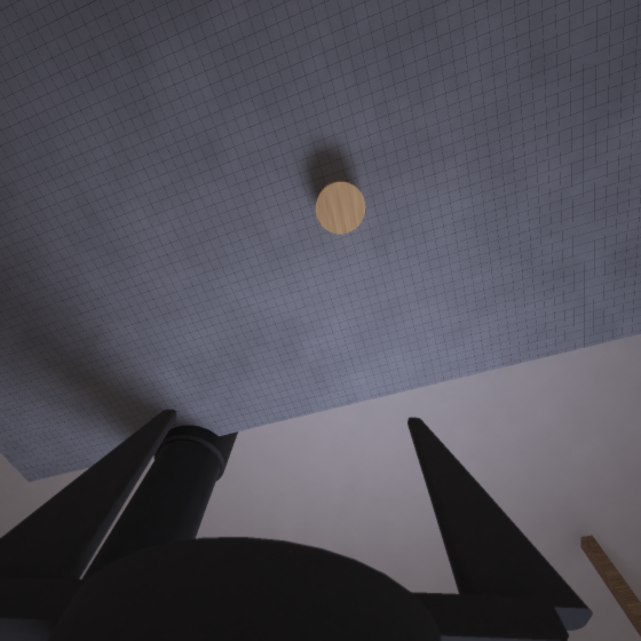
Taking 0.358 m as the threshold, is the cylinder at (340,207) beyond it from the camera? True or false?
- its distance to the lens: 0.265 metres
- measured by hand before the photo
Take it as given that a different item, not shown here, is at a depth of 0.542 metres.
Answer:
false
